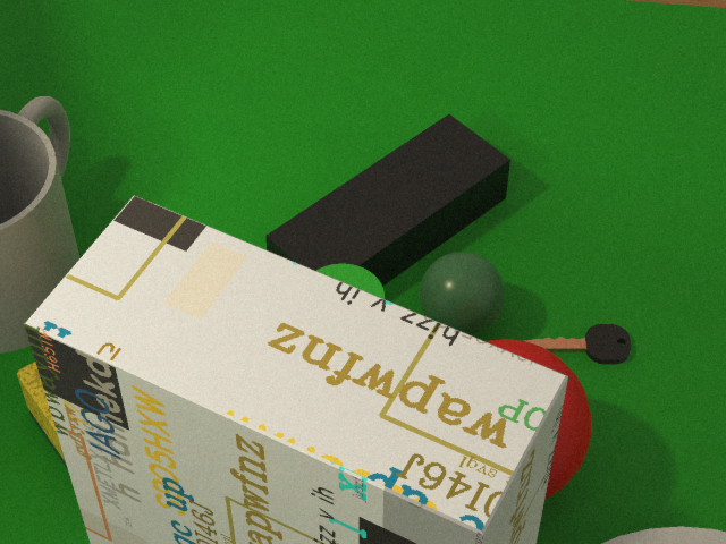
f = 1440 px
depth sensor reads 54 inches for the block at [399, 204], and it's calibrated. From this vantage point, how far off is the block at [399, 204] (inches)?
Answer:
54
